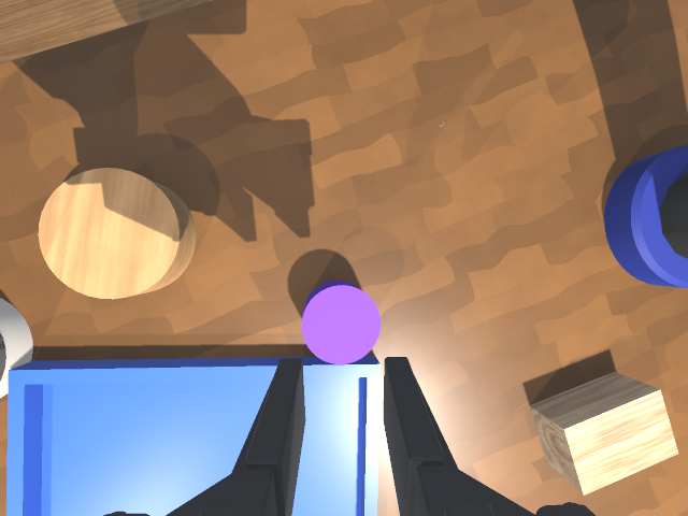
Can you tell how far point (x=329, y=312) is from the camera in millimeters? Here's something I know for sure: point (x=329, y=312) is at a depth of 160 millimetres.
You said it's 160 millimetres.
